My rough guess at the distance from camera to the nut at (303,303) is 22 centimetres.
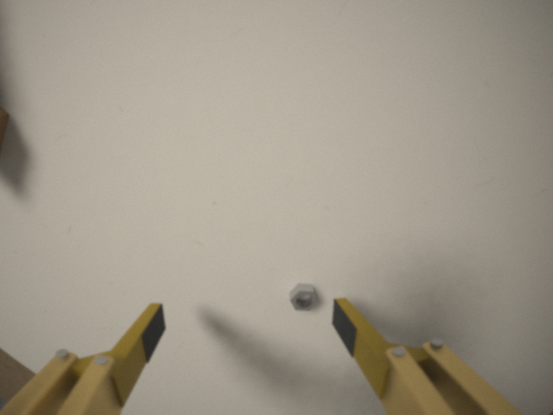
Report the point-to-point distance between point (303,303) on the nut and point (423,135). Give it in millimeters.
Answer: 102 millimeters
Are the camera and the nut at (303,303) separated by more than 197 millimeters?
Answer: No
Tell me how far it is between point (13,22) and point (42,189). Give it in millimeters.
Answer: 103 millimeters
